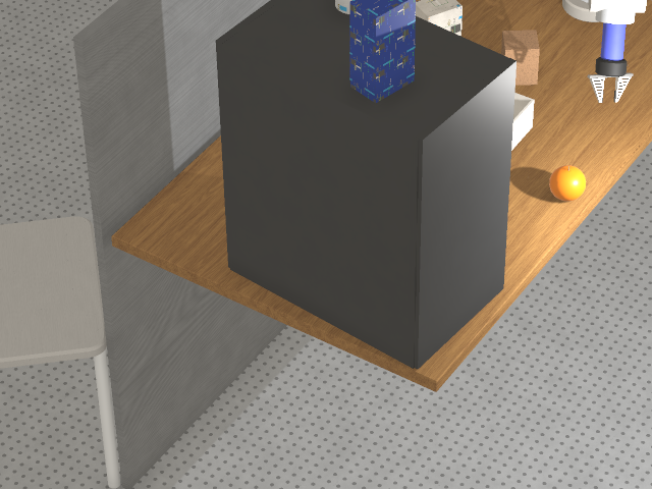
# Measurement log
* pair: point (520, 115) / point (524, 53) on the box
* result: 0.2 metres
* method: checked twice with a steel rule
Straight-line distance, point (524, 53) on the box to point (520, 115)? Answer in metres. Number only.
0.2
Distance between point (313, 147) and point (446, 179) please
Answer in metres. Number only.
0.25
